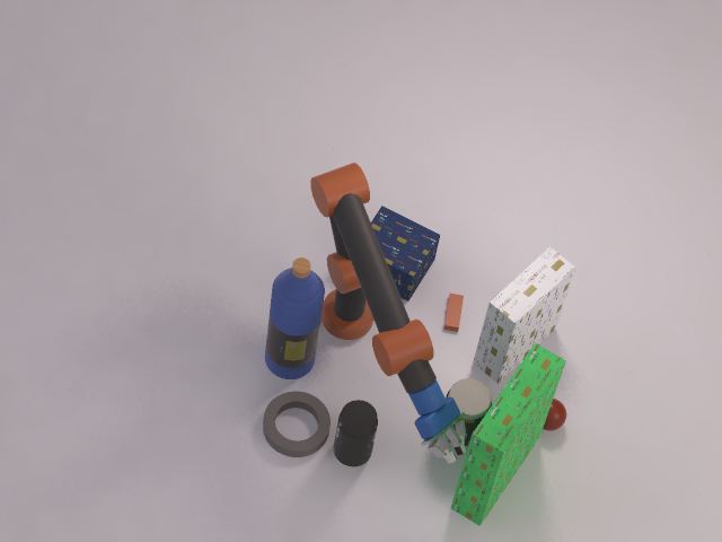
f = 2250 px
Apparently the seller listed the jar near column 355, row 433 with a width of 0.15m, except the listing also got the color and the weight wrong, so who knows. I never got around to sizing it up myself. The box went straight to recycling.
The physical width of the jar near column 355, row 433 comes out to 0.07m.
